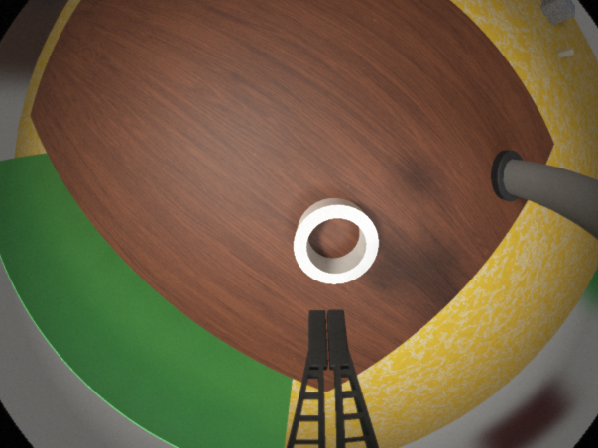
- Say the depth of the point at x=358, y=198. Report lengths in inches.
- 11.6 inches
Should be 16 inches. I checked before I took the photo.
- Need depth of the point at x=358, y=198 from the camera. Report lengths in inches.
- 16 inches
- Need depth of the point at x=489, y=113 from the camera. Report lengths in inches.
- 12.6 inches
